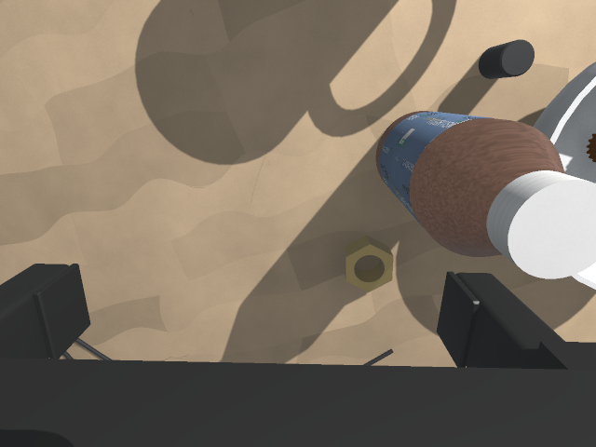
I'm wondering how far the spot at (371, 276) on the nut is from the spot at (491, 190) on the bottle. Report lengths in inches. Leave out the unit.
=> 5.9
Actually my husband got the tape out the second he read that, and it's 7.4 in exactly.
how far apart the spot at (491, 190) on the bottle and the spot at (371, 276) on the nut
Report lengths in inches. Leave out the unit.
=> 7.4
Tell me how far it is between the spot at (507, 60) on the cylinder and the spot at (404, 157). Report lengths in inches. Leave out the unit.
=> 4.2
